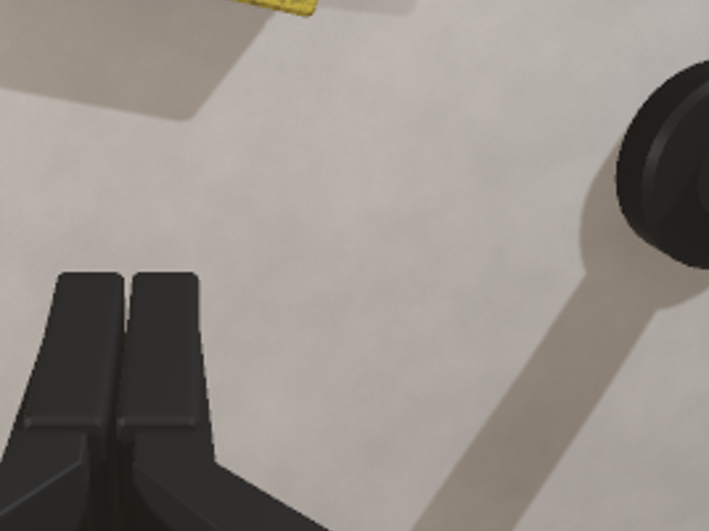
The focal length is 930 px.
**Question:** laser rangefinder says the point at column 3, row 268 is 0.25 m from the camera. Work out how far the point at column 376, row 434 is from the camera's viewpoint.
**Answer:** 0.318 m

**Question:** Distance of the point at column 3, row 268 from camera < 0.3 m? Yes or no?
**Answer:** yes

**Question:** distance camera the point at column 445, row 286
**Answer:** 0.304 m

